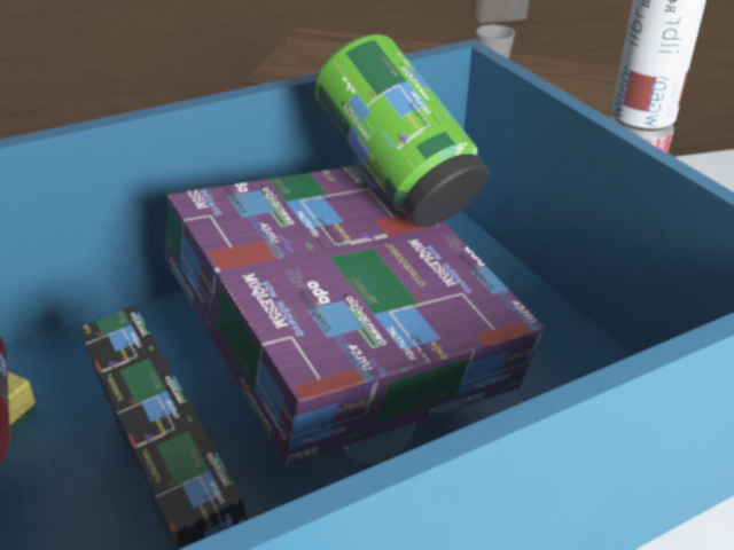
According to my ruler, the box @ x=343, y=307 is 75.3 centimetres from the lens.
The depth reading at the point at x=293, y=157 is 100.4 centimetres.
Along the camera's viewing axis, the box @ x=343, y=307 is 75.3 centimetres out.
